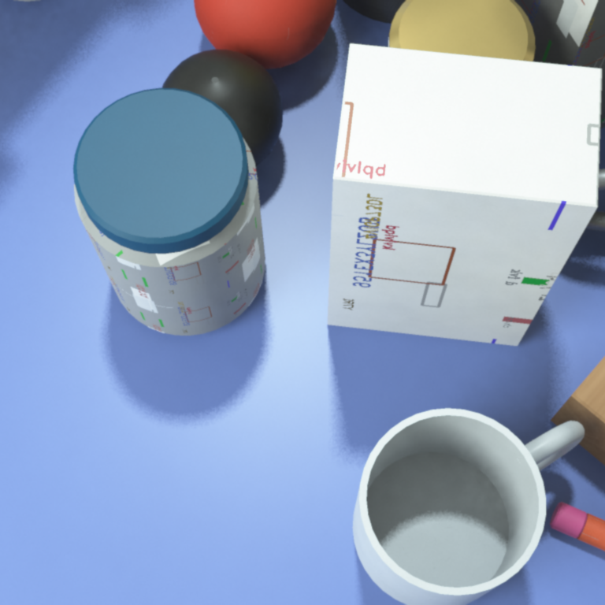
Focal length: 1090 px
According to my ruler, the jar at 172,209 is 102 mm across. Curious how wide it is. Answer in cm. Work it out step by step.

Actual span ≈ 10.2 cm (your figure)
No estimate is needed, so the answer is 10.2 cm.
